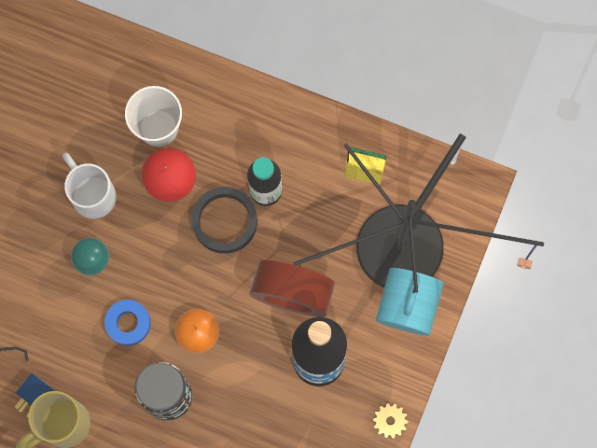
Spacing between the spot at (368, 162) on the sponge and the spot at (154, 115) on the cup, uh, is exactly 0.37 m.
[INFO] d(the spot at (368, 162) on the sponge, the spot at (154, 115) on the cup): 0.37 m
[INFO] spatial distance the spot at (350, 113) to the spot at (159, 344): 0.46 m
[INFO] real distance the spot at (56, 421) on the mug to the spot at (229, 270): 0.34 m
